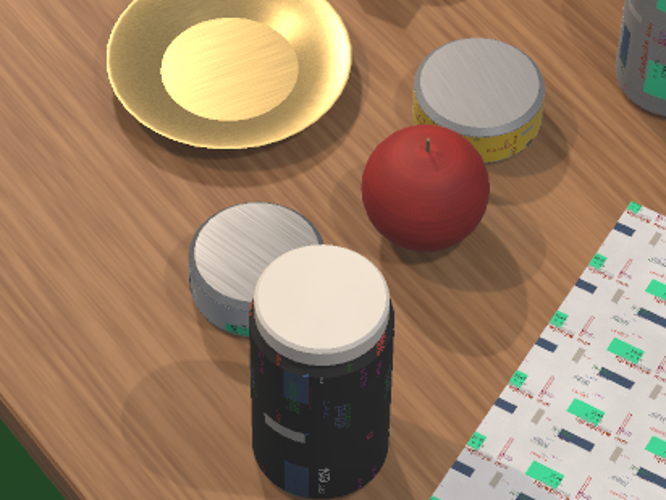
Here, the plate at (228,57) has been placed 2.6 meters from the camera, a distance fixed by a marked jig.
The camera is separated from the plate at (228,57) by 2.6 meters.
